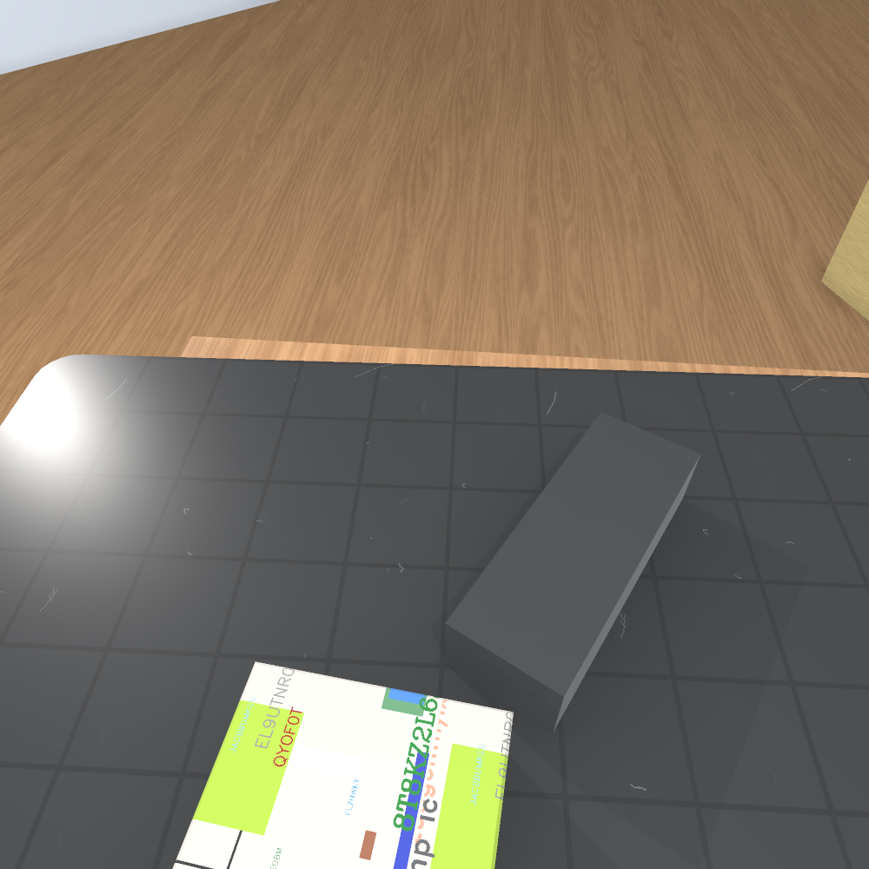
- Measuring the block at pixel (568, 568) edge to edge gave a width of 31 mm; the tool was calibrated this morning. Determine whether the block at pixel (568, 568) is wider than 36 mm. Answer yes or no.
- no
